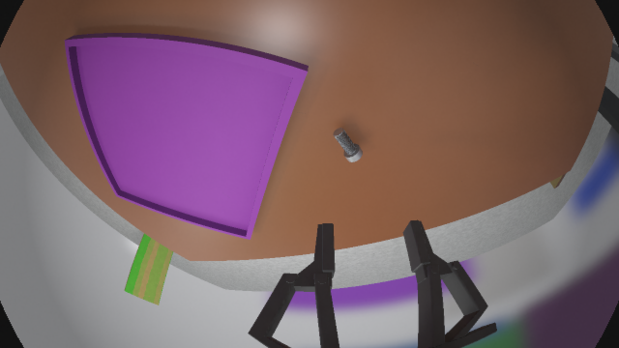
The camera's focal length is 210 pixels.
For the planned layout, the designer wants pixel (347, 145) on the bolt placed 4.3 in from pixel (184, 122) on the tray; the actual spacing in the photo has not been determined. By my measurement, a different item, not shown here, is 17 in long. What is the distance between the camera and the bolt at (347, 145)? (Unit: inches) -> 6.5 in
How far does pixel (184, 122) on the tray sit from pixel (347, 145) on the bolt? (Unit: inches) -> 5.7 in
